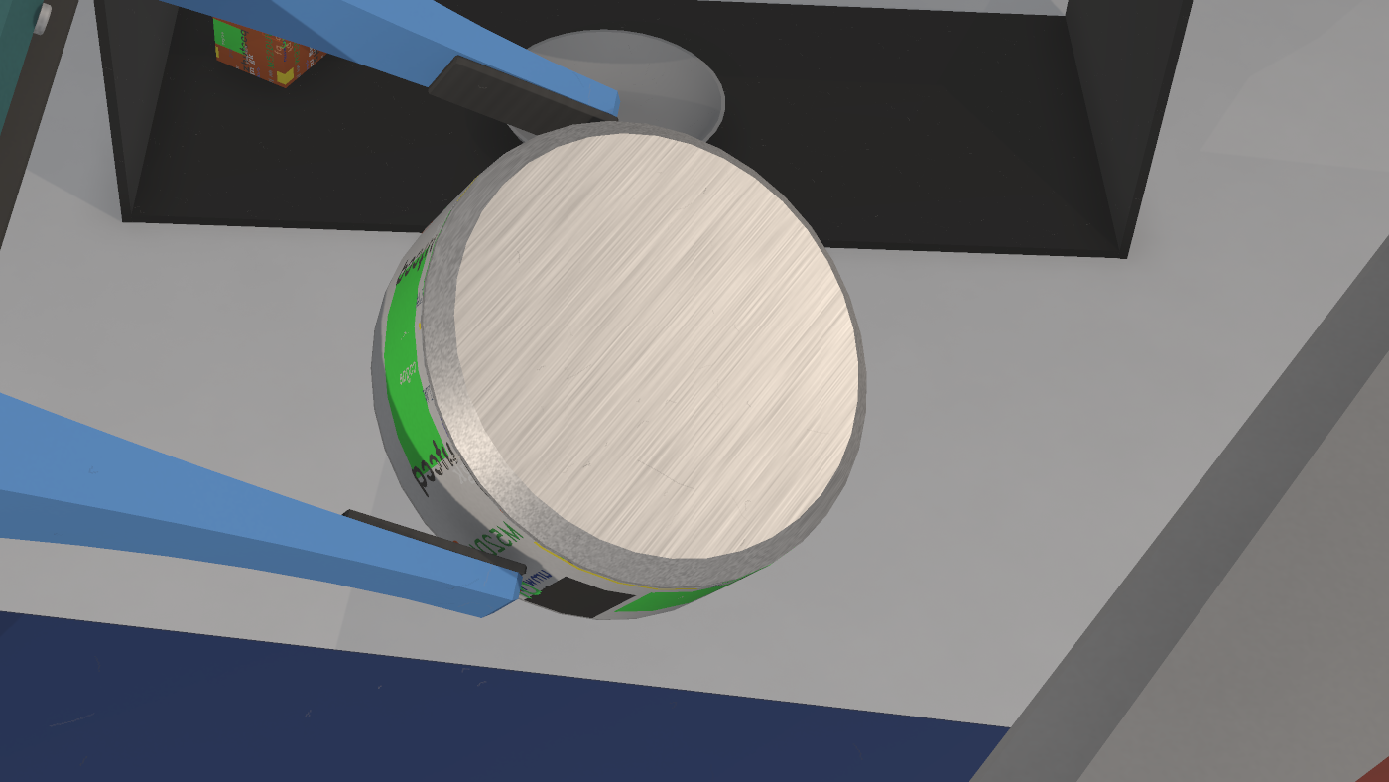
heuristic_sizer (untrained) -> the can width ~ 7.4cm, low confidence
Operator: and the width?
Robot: 8.4cm
